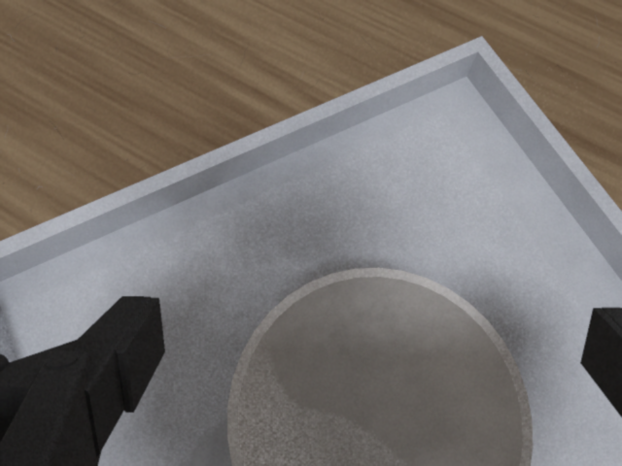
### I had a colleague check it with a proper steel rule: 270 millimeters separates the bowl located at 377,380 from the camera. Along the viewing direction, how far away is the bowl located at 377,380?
270 millimeters

